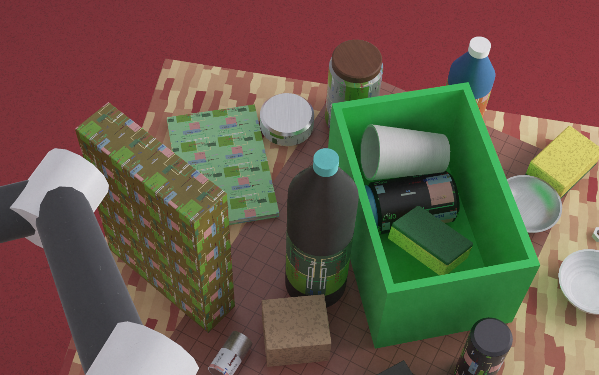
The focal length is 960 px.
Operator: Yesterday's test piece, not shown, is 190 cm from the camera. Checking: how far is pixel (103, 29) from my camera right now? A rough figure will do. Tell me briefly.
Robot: The depth of pixel (103, 29) is 288 cm.
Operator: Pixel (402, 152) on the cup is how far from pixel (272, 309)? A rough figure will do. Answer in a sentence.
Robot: Between pixel (402, 152) on the cup and pixel (272, 309), the distance is 28 cm.
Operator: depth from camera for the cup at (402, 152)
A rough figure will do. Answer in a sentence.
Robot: In camera coordinates, the cup at (402, 152) has a depth of 134 cm.
